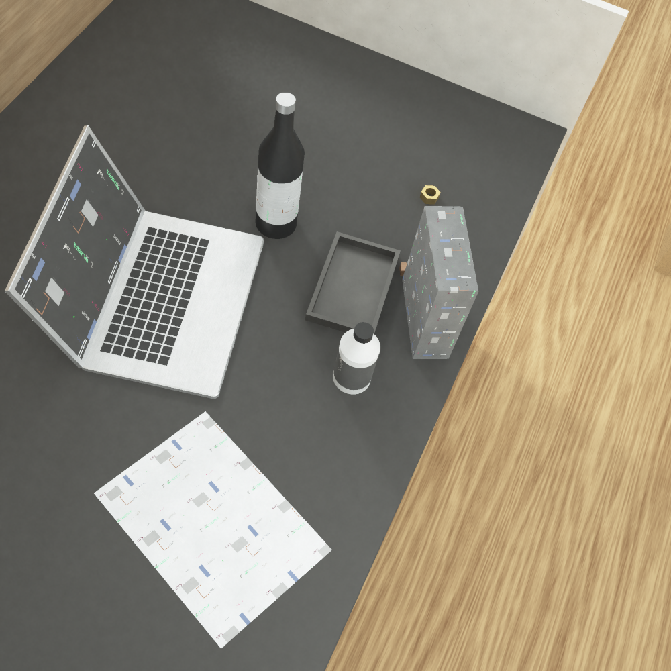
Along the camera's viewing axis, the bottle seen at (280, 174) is 1.41 m out.
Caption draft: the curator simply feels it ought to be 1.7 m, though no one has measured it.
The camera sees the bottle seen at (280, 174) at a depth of 1.41 m.
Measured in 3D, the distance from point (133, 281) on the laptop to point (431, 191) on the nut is 0.59 m.
